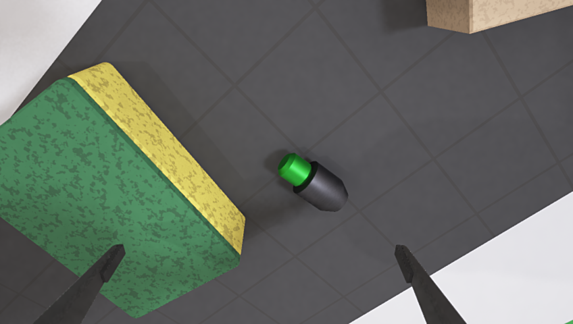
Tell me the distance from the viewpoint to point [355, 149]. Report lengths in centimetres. Roughly 17.1 cm
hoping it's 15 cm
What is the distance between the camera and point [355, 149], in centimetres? Roughly 17.1 cm
